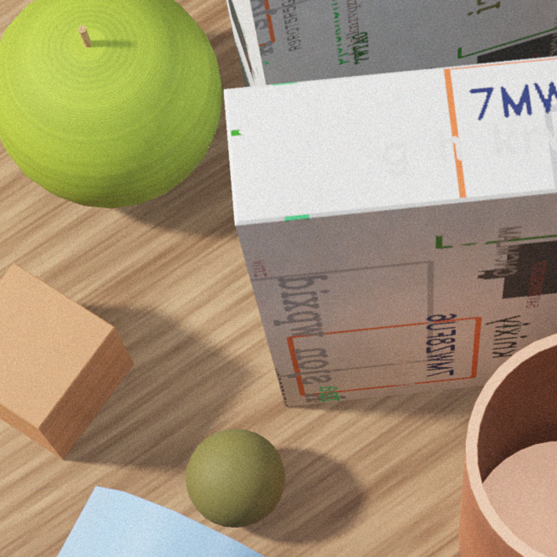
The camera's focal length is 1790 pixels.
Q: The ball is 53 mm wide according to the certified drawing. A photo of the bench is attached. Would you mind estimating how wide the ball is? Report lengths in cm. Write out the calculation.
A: True span = 5.3 cm (as stated)
Answer: 5.3 cm
